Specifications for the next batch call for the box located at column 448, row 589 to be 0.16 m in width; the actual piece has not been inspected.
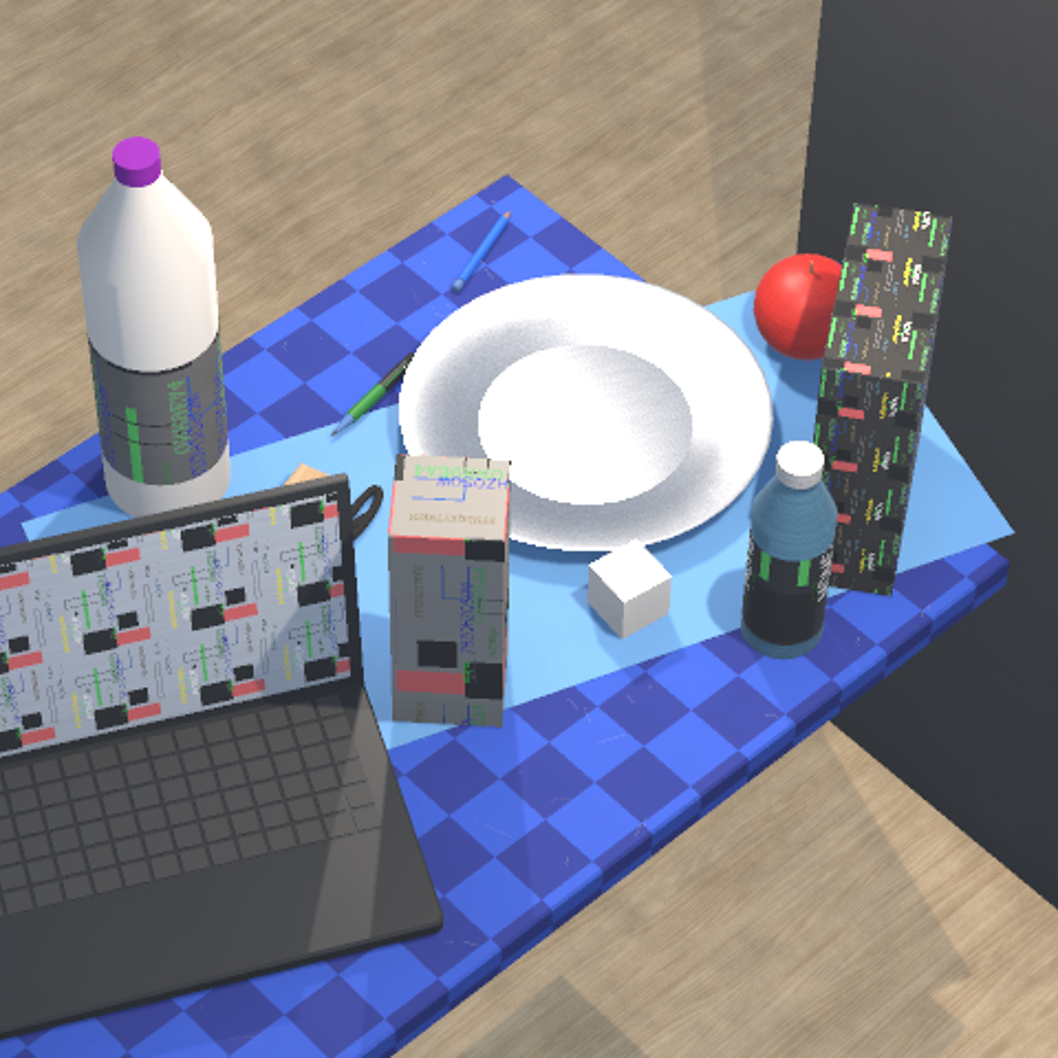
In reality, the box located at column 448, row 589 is 0.08 m wide.
